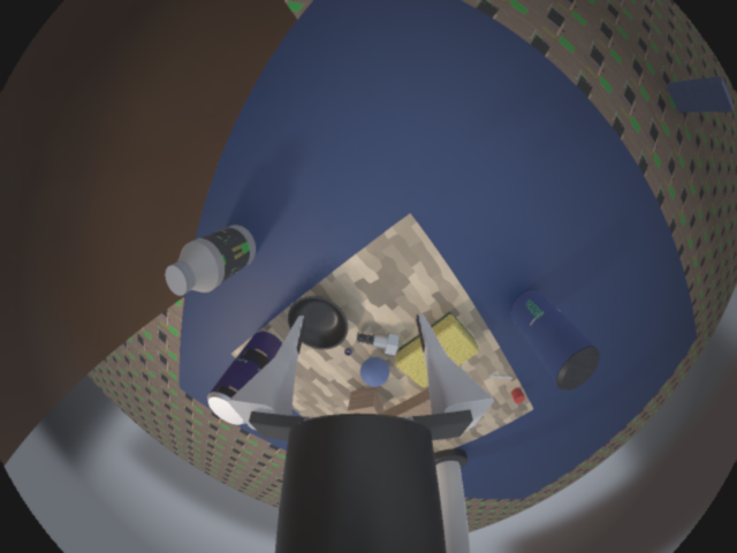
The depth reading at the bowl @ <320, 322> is 32 cm.
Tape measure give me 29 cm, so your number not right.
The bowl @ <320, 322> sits 29 cm from the camera.
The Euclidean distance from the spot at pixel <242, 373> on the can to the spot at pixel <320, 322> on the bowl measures 11 cm.
